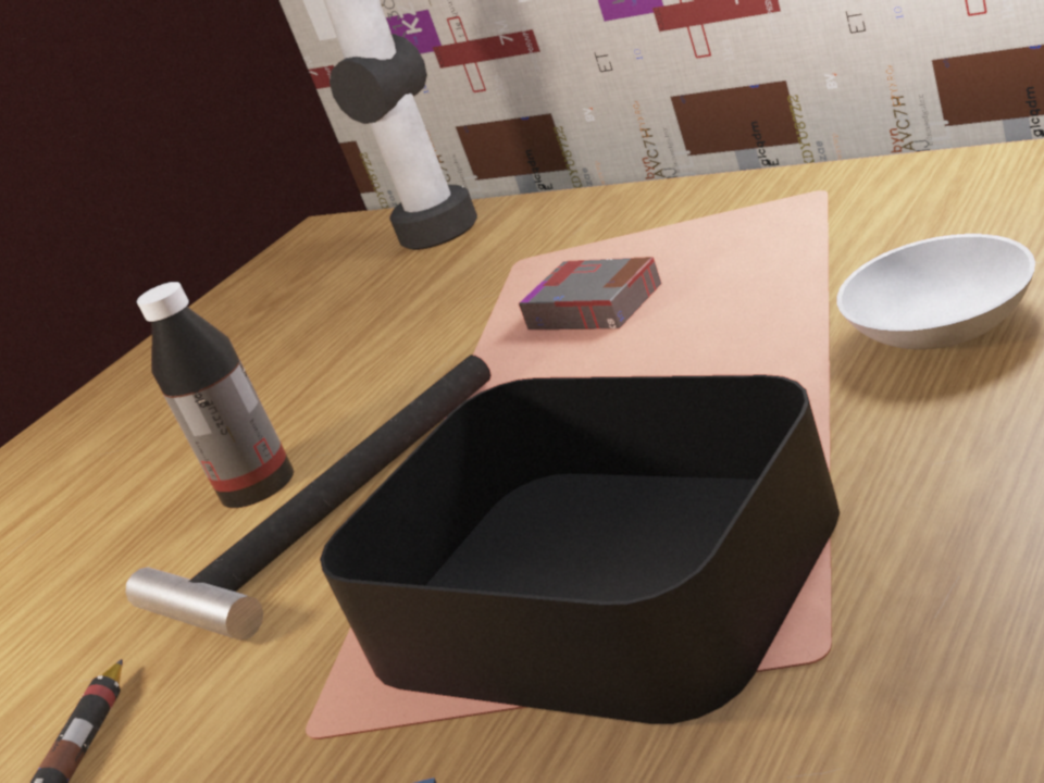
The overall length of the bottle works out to 167 millimeters.
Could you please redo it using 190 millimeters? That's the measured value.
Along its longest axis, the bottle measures 190 millimeters.
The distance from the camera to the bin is 940 millimeters.
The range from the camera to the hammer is 1040 millimeters.
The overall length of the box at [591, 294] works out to 119 millimeters.
